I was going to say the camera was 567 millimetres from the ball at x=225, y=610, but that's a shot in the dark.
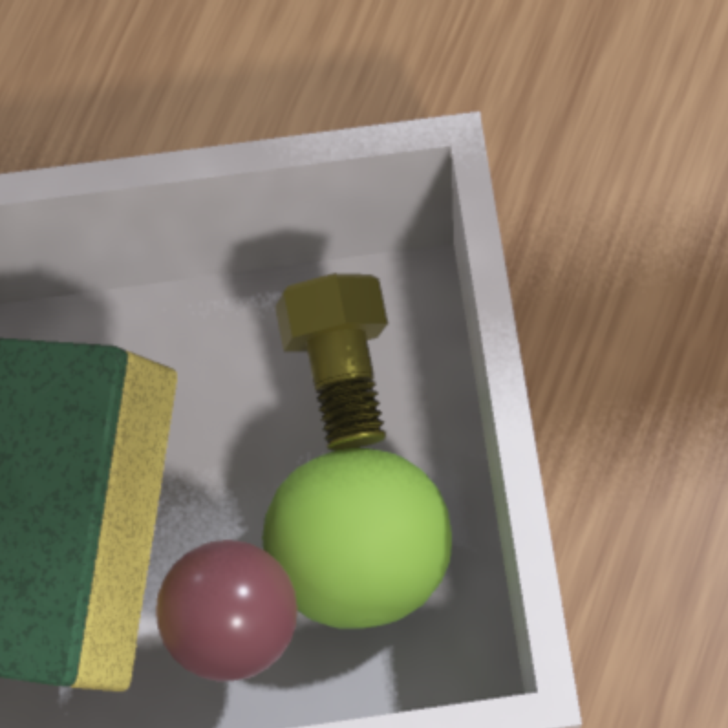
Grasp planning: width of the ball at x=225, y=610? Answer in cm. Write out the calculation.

Depth ≈ 57.3 cm
Opposite edges: (163, 642), (289, 579)
Size in pixels = √((289 − 163)² + (642 − 579)²) = 141 px
Focal length ≈ 1920 px
Real size = depth × size in pixels / focal length = 57.3 × 141 / 1920 = 4.2 cm
